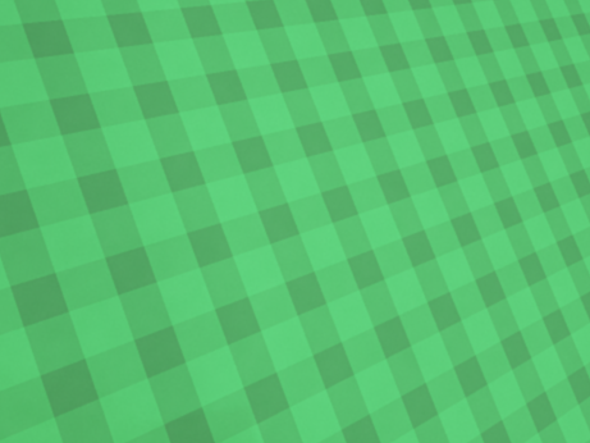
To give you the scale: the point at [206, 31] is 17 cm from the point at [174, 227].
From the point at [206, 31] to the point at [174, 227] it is 17 cm.
